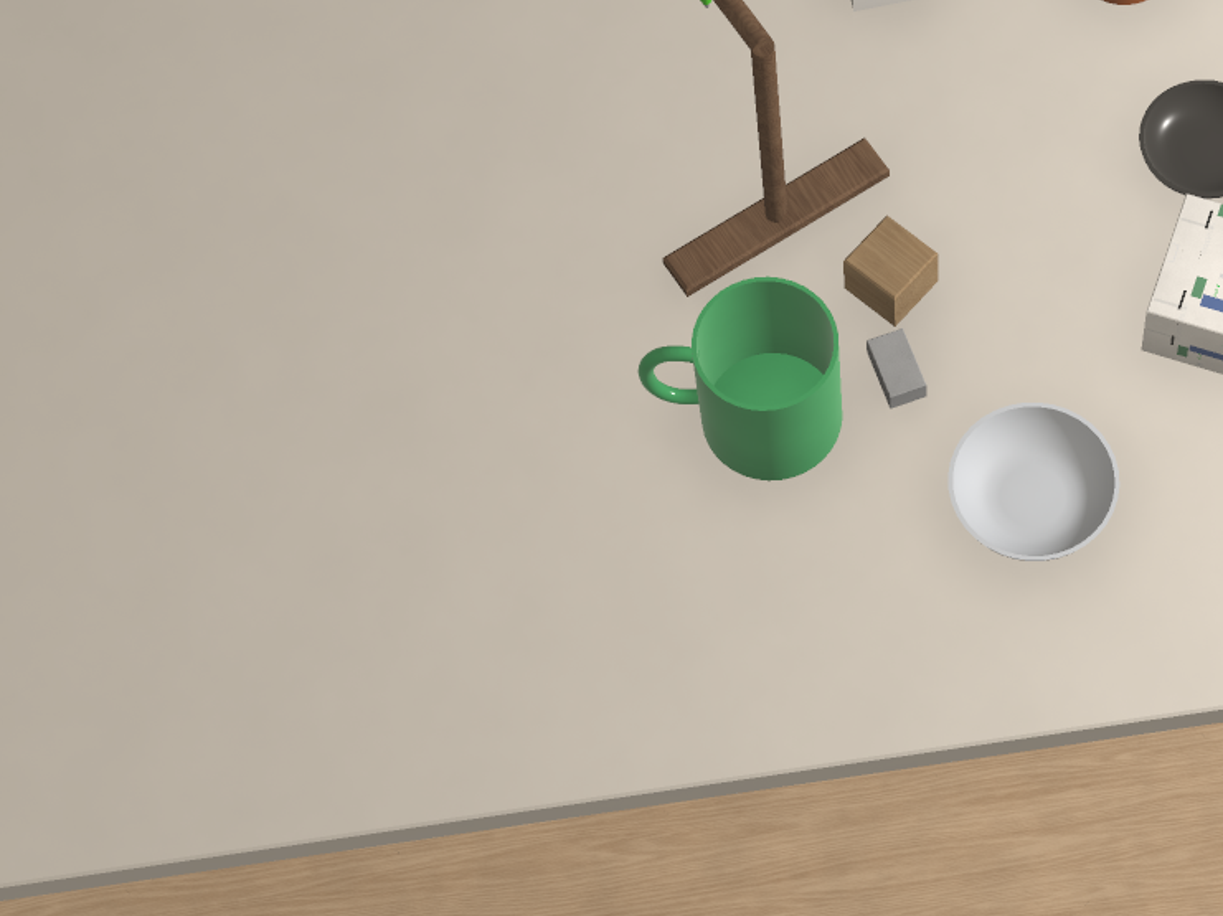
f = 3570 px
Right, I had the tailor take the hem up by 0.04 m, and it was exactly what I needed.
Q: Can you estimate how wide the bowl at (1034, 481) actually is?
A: Approximately 0.11 m.
